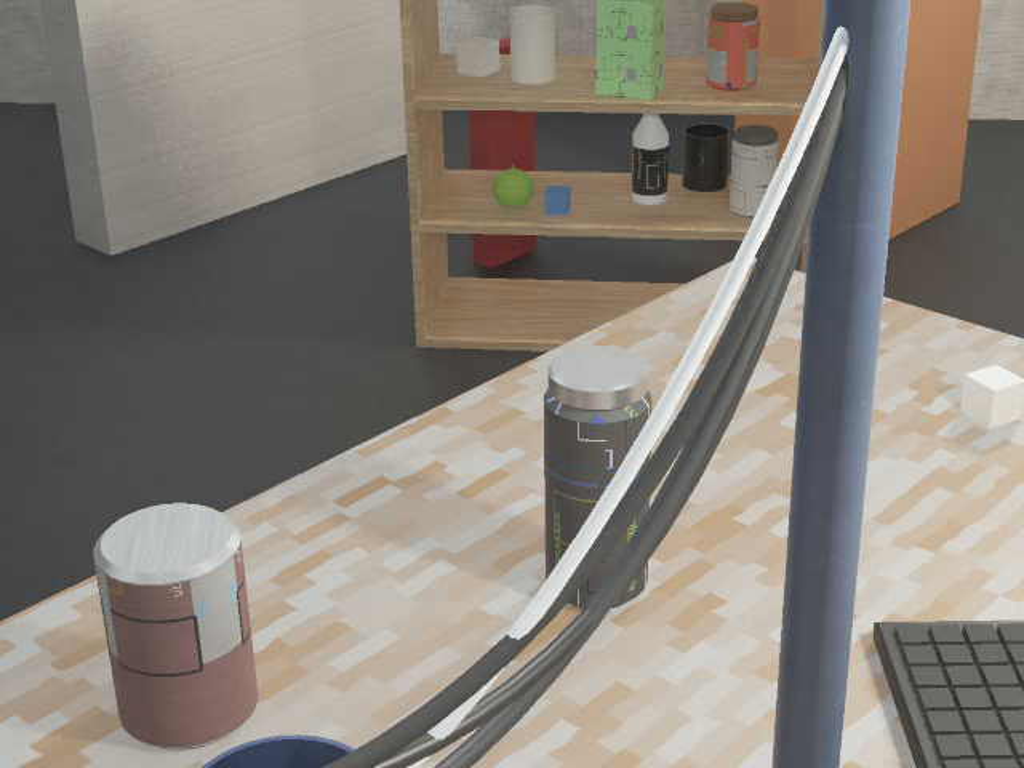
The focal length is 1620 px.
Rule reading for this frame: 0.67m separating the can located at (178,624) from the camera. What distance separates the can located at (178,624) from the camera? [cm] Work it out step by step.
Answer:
Depth = 67.0 cm (as stated)
So the depth is 67.0 cm.
